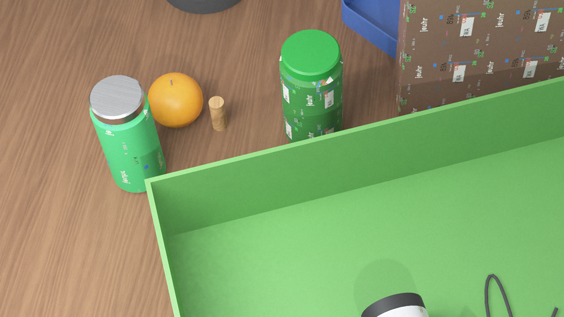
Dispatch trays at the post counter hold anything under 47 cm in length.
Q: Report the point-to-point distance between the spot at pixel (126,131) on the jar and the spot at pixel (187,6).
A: Roughly 29.8 cm
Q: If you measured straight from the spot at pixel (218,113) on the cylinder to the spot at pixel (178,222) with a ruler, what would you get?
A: Roughly 14.7 cm
